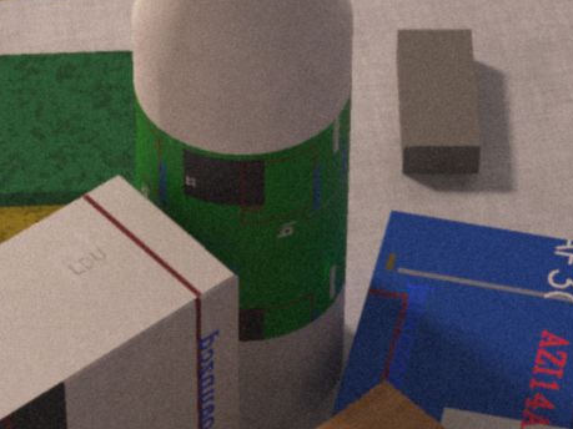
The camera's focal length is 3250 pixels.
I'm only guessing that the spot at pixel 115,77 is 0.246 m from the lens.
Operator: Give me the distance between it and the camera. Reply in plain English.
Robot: The spot at pixel 115,77 sits 1.025 m from the camera.
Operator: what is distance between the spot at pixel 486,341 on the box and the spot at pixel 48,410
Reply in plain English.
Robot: The direct distance between the spot at pixel 486,341 on the box and the spot at pixel 48,410 works out to 0.155 m.
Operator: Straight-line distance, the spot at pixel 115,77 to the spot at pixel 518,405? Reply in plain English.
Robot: The spot at pixel 115,77 and the spot at pixel 518,405 are 0.181 m apart.
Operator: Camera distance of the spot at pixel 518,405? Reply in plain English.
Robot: Along the camera's viewing axis, the spot at pixel 518,405 is 0.931 m out.
